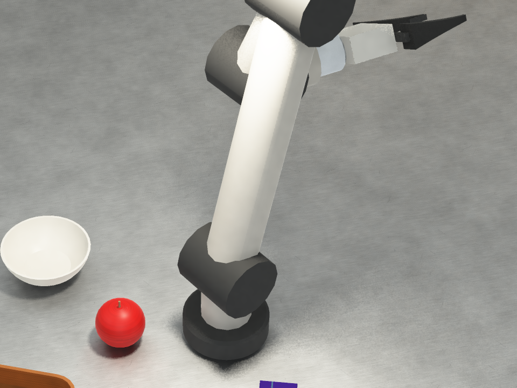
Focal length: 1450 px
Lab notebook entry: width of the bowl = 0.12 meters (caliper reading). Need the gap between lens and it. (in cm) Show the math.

Real size ≈ 12.0 cm (as stated)
Opposite edges: (0, 250), (89, 250)
Apparent size = 89 − 0 = 89 px
Depth = focal length × real size ÷ apparent size = 1450 × 12.0 ÷ 89 = 195.5 cm
